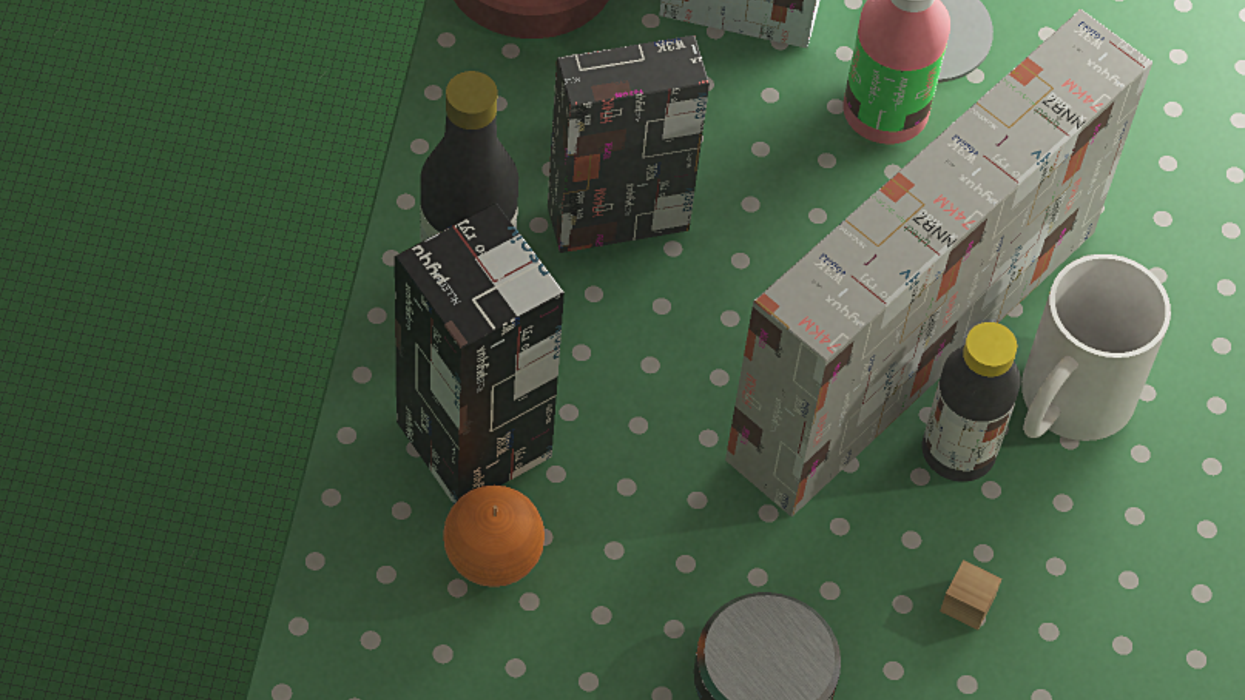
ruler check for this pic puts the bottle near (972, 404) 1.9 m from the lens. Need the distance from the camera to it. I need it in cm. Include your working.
Distance = 190.0 cm, as given
No estimate is needed, so the answer is 190.0 cm.
